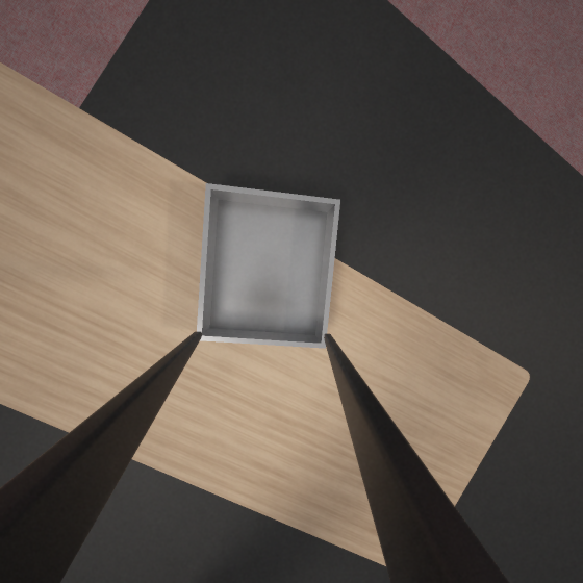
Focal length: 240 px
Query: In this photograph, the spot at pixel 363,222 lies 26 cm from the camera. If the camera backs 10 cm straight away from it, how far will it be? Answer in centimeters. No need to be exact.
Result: 36 cm
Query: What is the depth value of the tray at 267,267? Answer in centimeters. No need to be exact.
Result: 25 cm
